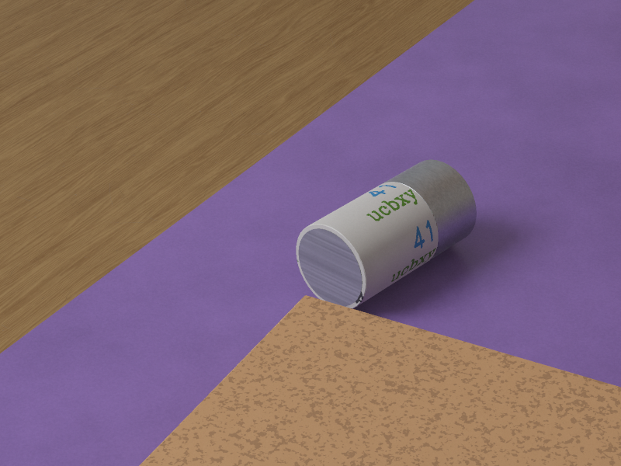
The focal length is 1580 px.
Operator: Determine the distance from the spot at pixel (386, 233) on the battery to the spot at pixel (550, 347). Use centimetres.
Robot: 5.4 cm
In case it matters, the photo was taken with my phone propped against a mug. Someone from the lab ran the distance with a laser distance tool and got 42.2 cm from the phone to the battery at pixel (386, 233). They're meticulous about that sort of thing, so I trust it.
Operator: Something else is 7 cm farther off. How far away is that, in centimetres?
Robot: 49.2 cm
